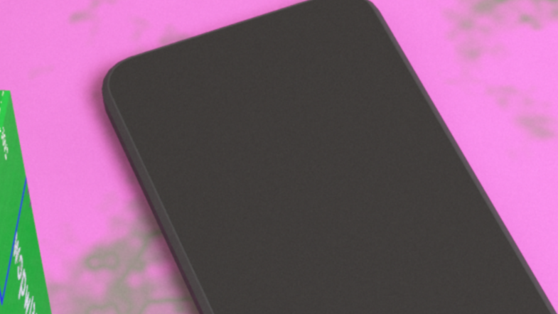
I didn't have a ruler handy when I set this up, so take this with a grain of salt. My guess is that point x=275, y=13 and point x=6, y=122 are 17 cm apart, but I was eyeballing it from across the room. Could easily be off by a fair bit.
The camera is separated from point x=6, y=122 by 32.6 cm.
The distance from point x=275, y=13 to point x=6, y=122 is 22.7 cm.
